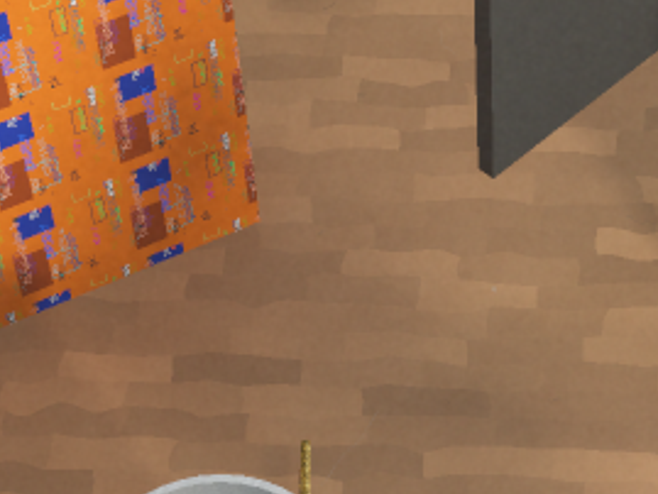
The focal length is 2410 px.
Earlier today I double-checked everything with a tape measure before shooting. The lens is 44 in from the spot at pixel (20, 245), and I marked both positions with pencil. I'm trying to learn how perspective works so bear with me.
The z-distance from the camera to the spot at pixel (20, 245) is 44 in.
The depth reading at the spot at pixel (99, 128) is 42.9 in.
